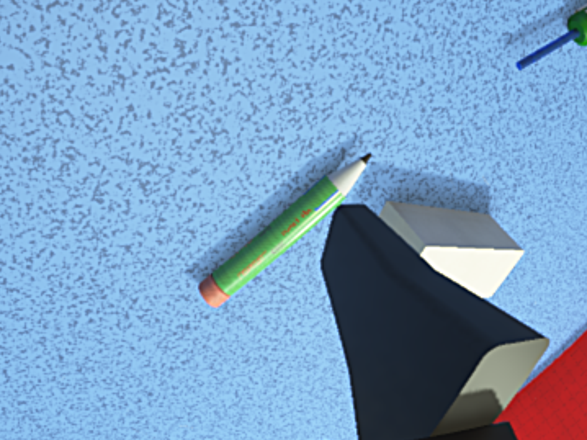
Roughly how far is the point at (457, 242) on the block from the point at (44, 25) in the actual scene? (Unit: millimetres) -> 233 millimetres.
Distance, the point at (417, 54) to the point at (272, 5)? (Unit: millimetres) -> 82 millimetres.
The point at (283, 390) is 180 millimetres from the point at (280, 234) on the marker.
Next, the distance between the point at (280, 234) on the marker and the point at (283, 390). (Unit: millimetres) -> 180 millimetres.
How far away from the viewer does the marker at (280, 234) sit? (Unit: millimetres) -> 242 millimetres.
